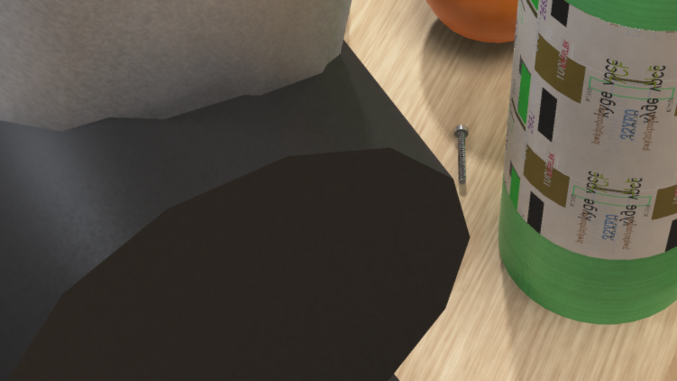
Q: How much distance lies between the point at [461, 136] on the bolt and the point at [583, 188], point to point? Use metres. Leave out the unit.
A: 0.114
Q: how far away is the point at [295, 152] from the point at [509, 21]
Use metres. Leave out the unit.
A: 0.331
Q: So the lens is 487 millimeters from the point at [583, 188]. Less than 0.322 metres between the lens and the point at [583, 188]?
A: No
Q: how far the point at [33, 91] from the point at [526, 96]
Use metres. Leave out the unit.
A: 0.227
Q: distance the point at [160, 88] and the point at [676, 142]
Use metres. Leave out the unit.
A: 0.229
